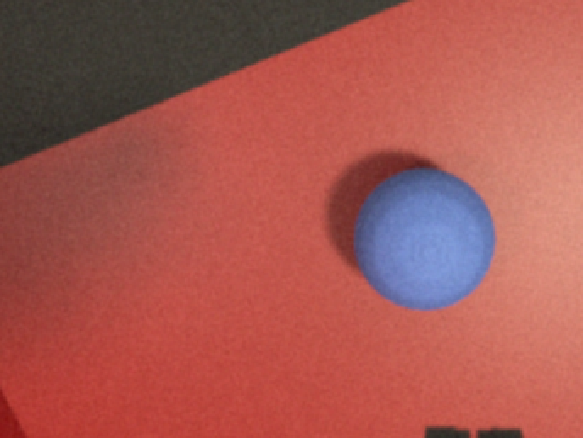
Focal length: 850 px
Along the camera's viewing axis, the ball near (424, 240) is 34.6 cm out.
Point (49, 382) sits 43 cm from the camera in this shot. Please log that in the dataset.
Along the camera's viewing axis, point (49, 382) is 43 cm out.
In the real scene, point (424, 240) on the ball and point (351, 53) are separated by 10.2 cm, point to point.
